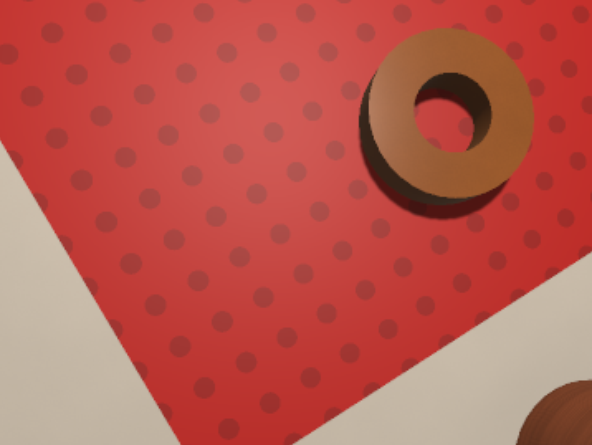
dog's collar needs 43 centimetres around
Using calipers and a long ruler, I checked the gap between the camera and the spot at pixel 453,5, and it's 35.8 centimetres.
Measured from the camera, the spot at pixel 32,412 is 31.1 centimetres away.
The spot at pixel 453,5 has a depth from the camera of 35.8 centimetres.
